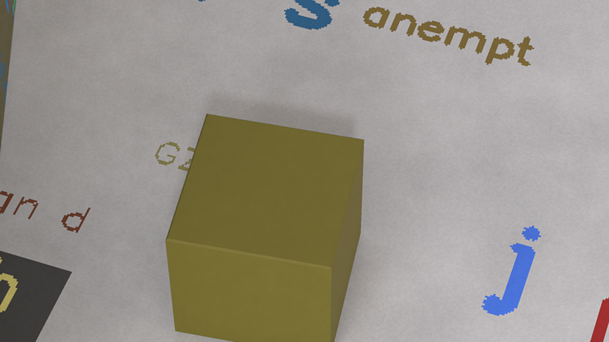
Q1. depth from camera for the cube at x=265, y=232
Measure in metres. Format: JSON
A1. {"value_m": 0.466}

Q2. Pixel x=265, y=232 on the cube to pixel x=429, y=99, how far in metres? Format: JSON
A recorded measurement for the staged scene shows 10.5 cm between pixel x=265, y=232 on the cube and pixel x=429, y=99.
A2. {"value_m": 0.105}

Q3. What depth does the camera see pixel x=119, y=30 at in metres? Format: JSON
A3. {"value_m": 0.567}

